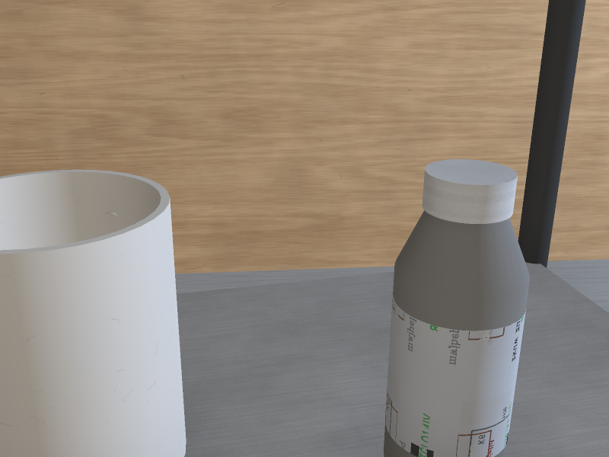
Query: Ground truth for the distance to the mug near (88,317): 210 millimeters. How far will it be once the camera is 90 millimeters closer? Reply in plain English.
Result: It works out to 120 millimeters.
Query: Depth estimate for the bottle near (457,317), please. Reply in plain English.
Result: The bottle near (457,317) has a depth from the camera of 225 millimeters.
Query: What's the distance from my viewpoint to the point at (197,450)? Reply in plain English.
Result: The depth of the point at (197,450) is 275 millimeters.
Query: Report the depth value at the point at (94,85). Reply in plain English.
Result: The point at (94,85) is at a depth of 715 millimeters.
